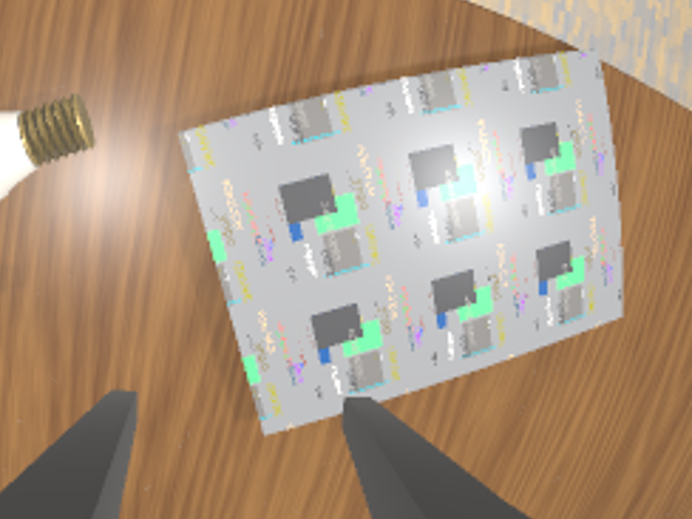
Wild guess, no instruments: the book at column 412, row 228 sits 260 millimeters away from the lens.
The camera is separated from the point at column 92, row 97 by 234 millimeters.
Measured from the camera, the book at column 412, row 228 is 270 millimeters away.
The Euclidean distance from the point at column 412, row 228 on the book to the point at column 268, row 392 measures 104 millimeters.
